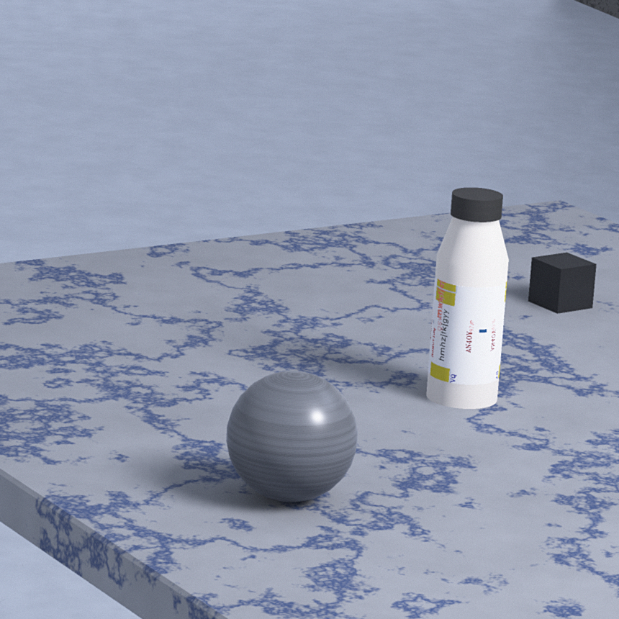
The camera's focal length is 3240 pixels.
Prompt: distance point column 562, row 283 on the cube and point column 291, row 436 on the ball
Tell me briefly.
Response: Roughly 45 cm.

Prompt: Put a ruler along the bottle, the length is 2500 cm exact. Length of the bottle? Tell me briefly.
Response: I think there's been a mix-up: it looks like 13 cm, not 2500 cm.

